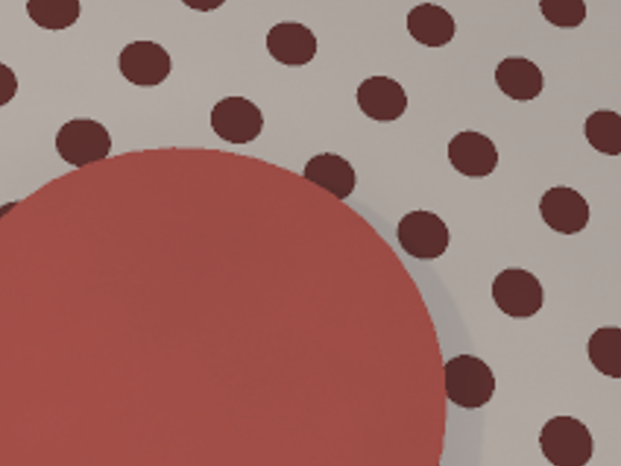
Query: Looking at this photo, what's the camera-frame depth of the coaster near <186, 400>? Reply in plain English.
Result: The camera is separated from the coaster near <186, 400> by 7.8 inches.
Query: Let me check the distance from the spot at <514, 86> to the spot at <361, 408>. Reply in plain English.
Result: The Euclidean distance from the spot at <514, 86> to the spot at <361, 408> measures 3.1 inches.
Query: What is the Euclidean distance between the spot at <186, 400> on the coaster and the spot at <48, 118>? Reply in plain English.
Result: The segment joining the spot at <186, 400> on the coaster and the spot at <48, 118> has a length of 2.5 inches.
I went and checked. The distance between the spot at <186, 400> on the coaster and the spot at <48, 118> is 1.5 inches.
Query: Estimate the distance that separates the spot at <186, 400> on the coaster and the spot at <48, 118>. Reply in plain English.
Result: Measured in 3D, the distance from the spot at <186, 400> on the coaster to the spot at <48, 118> is 1.5 inches.
